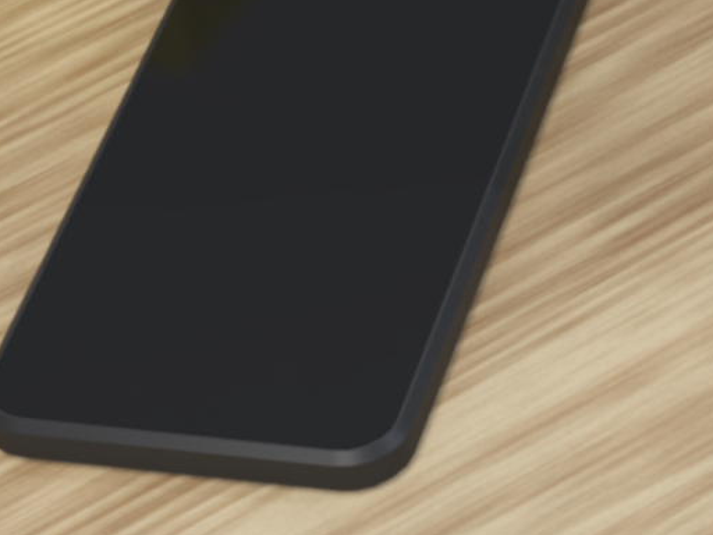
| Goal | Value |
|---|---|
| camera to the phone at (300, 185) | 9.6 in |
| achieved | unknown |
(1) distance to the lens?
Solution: About 26.8 in.
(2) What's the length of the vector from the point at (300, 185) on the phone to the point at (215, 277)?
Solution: About 1 in.
